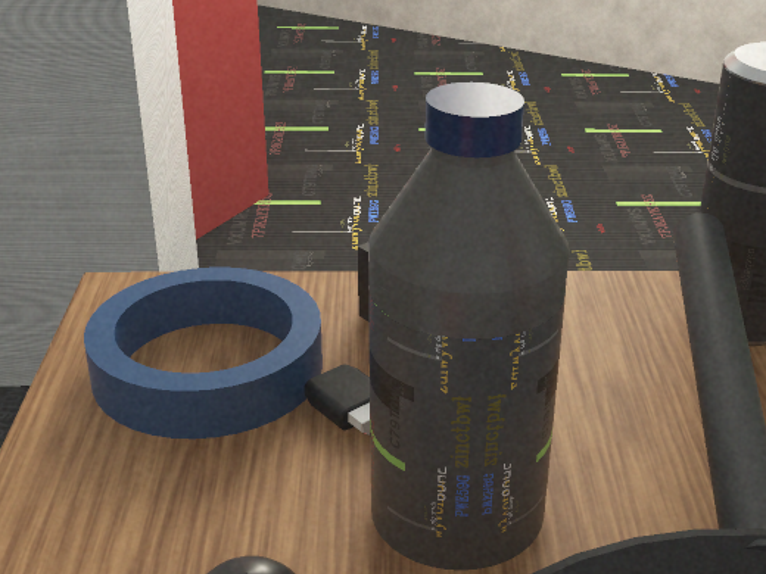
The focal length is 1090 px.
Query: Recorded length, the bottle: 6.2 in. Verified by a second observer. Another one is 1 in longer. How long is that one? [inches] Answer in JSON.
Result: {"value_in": 7.2}
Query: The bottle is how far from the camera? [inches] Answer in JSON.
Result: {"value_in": 12.4}
